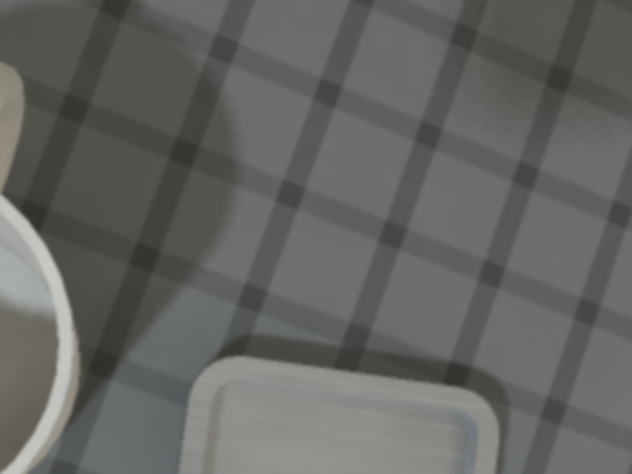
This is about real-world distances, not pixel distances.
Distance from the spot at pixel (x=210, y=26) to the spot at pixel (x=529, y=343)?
Around 14.9 cm.
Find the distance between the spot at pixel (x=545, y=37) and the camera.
Around 48.9 cm.
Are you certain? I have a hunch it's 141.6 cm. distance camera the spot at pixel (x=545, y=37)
Around 48.9 cm.
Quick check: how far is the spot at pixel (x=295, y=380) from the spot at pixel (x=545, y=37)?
Around 15 cm.
